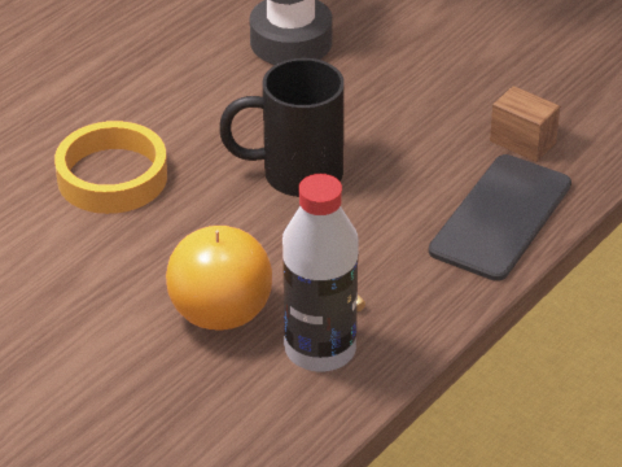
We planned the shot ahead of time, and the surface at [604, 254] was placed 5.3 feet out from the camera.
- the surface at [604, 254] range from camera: 5.3 feet
